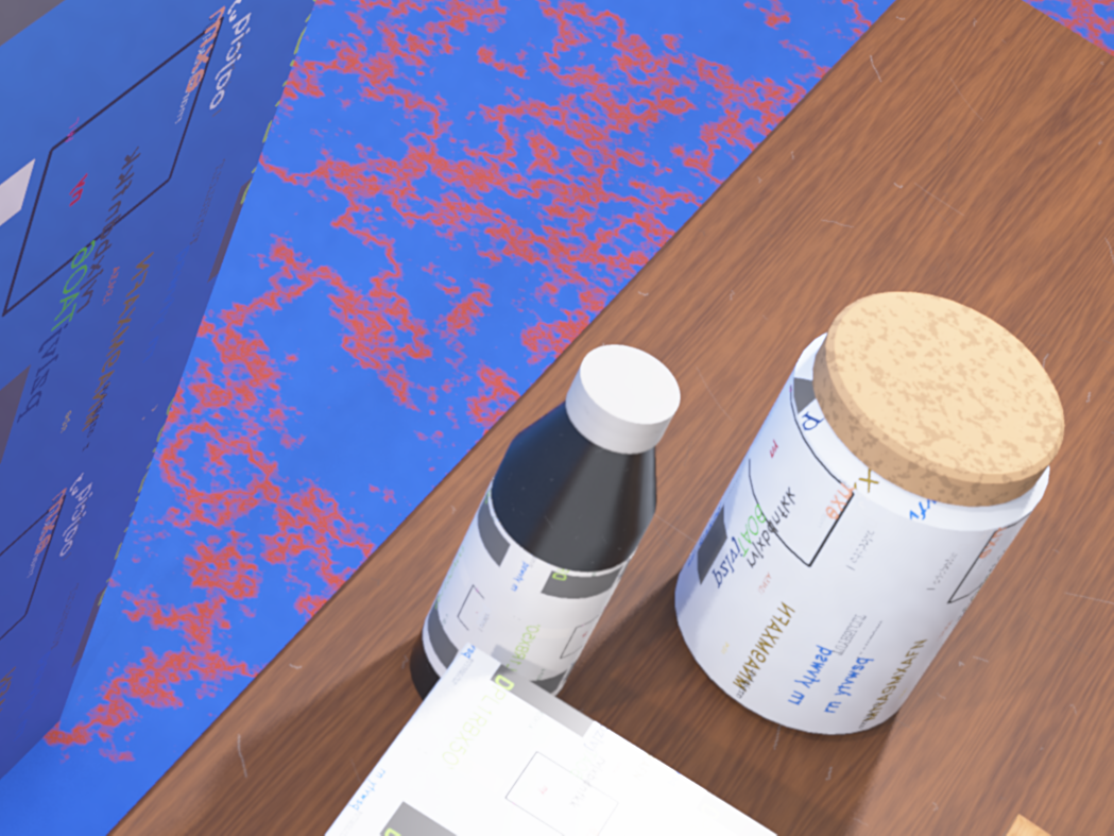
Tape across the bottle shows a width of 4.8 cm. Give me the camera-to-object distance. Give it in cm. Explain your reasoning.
True span = 4.8 cm (given)
Endpoints: (482, 501), (624, 571)
Span in pixels = sqrt((624 - 482)^2 + (571 - 501)^2) = 158 px
Focal length: about 3070 px
Distance from the camera = focal length * true span / span in pixels = 3070 * 4.8 / 158 = 93.3 cm
